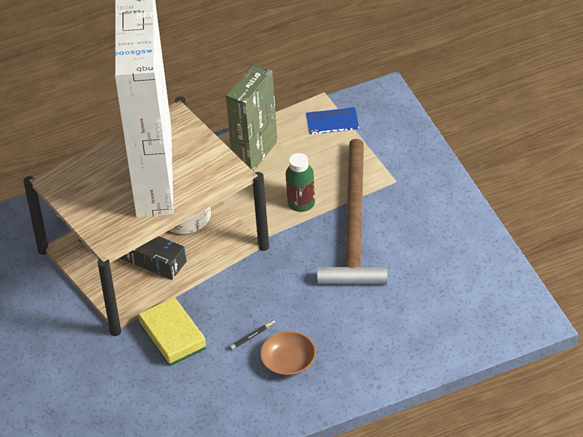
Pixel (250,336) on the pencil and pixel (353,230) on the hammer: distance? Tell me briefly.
Straight line: 0.26 m.
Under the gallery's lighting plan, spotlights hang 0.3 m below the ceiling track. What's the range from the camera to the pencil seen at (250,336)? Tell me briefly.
Maybe 3.14 m.
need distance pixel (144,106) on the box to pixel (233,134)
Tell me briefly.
About 0.42 m, straight-line.
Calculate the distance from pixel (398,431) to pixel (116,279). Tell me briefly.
0.88 m or so.
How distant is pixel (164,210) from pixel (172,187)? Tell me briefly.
Estimated: 0.05 m.
